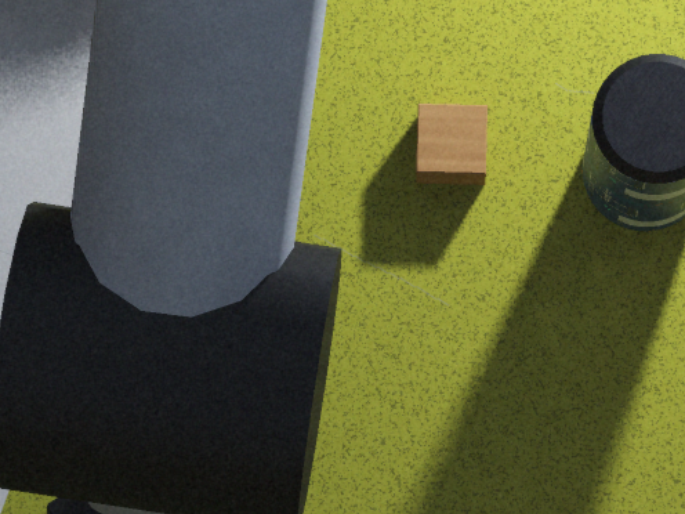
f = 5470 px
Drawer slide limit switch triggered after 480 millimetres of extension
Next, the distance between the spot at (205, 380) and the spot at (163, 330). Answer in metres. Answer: 0.02 m
